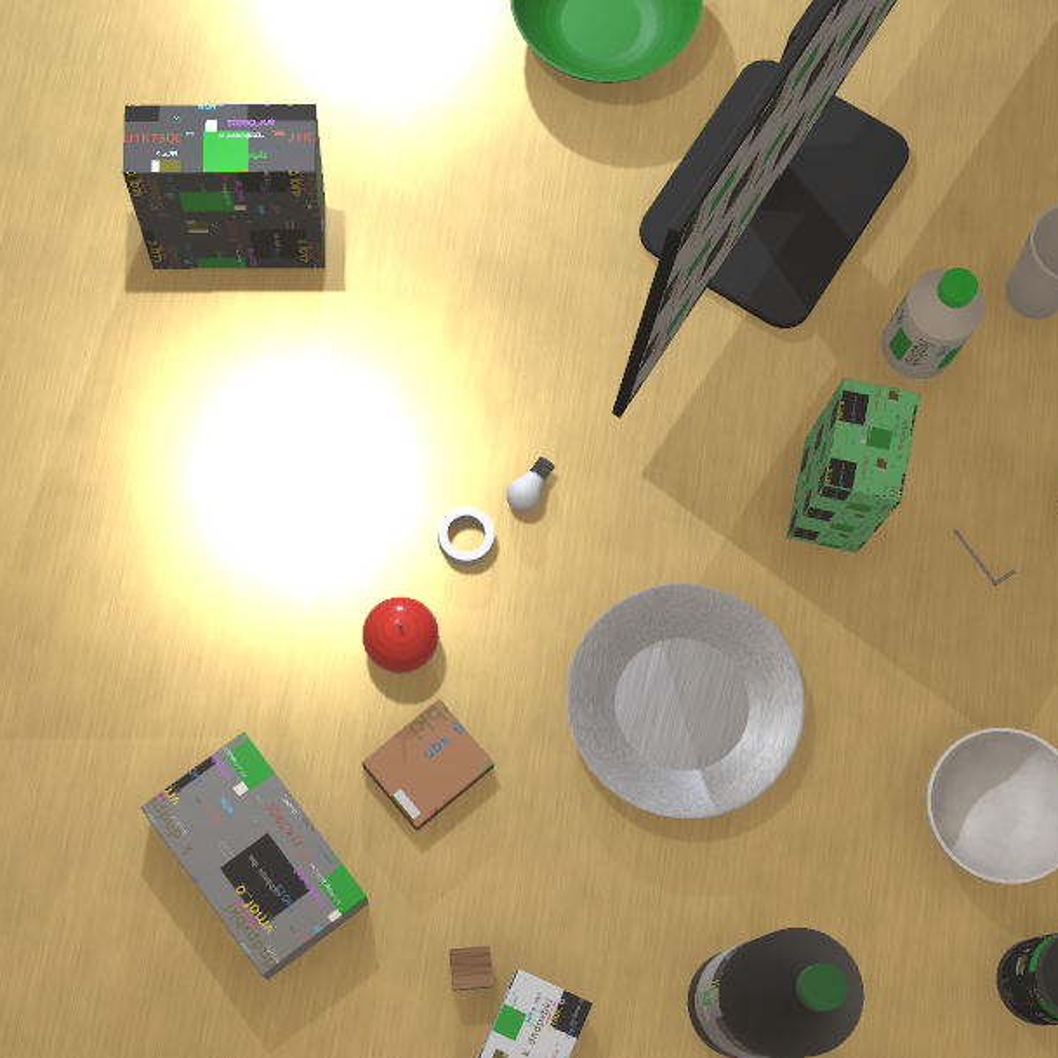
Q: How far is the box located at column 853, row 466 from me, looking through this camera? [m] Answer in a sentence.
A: The distance between the lens and the box located at column 853, row 466 is 1.47 metres.
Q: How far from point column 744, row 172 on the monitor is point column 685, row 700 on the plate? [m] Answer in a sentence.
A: Measured point to point, point column 685, row 700 on the plate and point column 744, row 172 on the monitor are 0.45 metres apart.
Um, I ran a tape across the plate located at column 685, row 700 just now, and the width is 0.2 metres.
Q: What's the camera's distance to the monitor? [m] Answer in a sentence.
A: Measured from the camera, the monitor is 1.37 metres away.
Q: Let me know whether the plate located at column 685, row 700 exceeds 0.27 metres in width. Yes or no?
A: No
